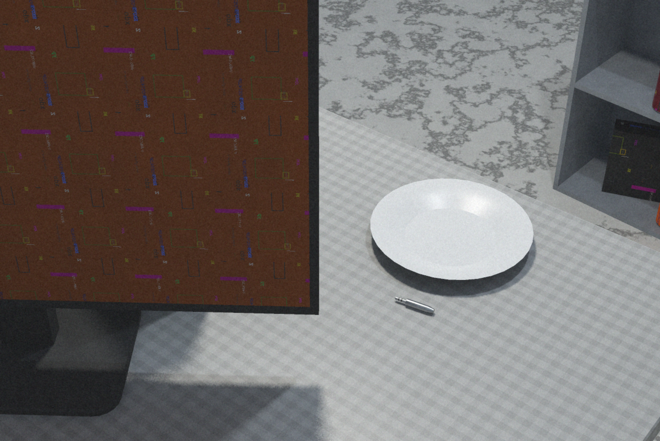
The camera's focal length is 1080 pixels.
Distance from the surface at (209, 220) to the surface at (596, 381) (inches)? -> Just about 17.1 inches.
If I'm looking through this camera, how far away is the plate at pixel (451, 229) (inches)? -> I'd say 51.4 inches.
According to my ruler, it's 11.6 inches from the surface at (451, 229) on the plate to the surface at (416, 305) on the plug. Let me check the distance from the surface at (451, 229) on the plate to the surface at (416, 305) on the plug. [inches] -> Based on your figure, 11.6 inches.
